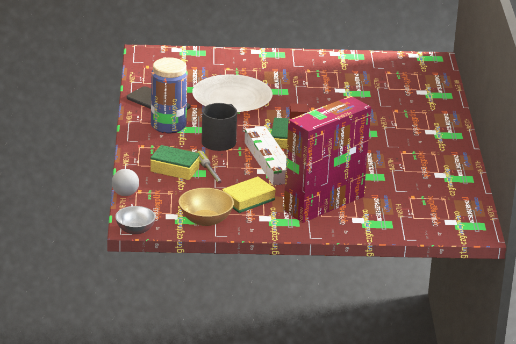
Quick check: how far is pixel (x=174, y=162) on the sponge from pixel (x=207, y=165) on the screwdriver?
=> ~0.08 m
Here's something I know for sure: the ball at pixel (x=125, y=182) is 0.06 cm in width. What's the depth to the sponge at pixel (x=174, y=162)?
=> ~3.79 m
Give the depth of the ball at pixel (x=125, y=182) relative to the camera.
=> ~3.7 m
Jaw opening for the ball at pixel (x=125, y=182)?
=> That 0.06 cm doesn't fit this picture. I'd estimate 0.06 m.
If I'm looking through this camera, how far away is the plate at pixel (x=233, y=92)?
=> ~4.14 m
